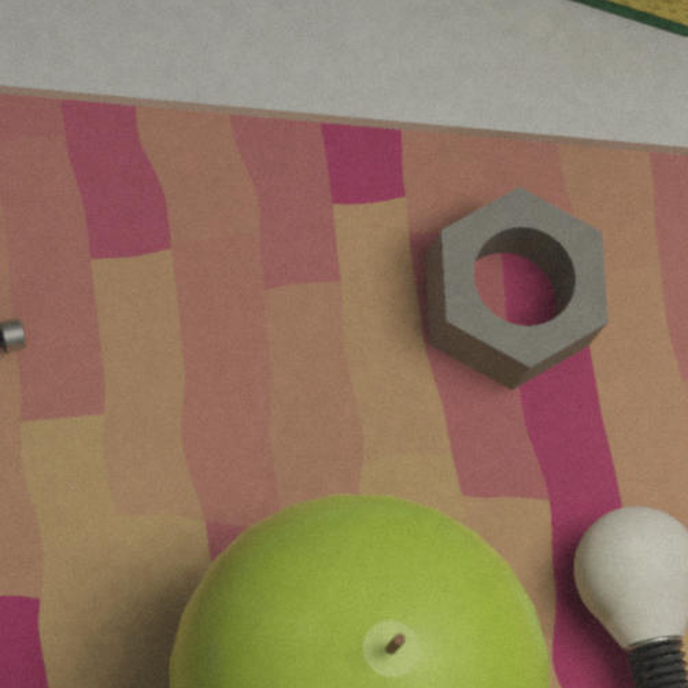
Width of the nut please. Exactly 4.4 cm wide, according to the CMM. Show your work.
Actual size ≈ 4.4 cm, as given
No estimate is needed, so the answer is 4.4 cm.
